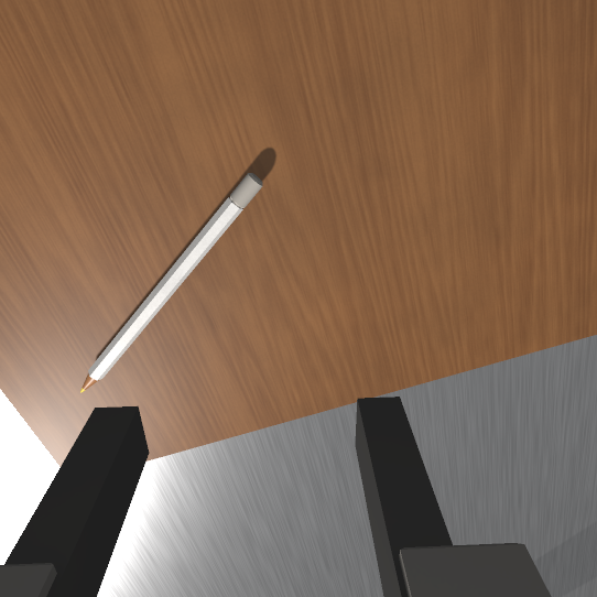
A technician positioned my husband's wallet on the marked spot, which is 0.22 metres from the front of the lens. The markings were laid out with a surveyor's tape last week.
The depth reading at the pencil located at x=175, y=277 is 0.19 metres.
